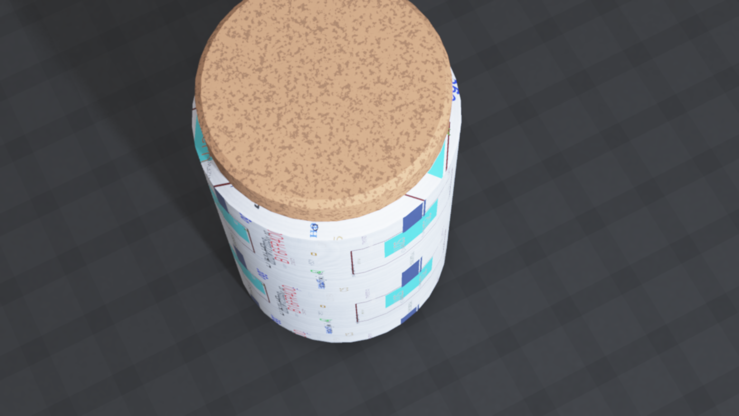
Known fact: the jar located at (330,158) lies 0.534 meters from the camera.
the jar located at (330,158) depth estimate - 0.534 meters.
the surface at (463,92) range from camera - 0.758 meters.
